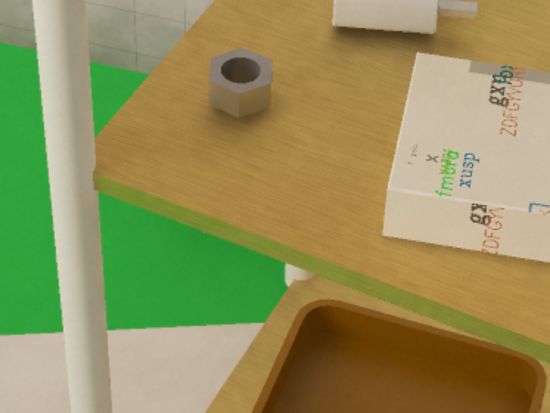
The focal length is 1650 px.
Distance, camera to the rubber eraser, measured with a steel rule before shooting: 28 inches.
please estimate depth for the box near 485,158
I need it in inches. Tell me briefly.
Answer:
24.9 inches or so.
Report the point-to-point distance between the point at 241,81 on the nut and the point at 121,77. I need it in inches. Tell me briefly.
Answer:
The distance is about 18.4 inches.
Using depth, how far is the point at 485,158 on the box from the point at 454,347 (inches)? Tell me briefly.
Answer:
Close to 13.1 inches.
